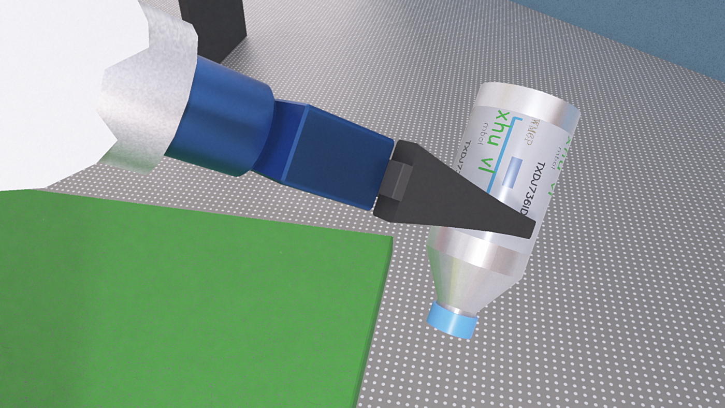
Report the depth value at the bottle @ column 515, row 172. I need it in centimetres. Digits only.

32

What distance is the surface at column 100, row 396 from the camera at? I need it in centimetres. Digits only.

49.6

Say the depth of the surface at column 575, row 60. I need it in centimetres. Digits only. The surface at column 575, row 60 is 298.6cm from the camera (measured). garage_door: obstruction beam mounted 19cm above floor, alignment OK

298.6

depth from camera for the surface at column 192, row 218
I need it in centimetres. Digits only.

69.3

